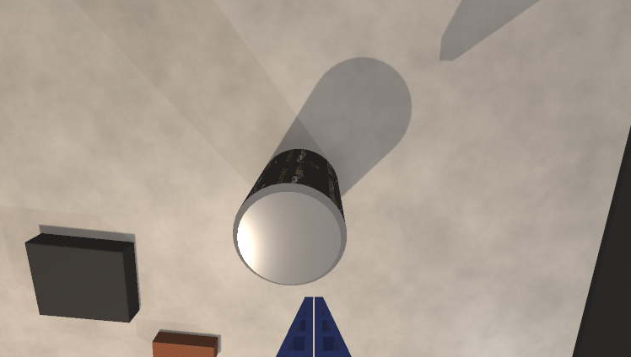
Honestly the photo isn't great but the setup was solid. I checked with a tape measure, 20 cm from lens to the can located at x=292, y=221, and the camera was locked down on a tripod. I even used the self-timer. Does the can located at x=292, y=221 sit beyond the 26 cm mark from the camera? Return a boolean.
False
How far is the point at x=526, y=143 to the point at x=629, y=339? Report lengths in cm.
It comes to 49 cm.
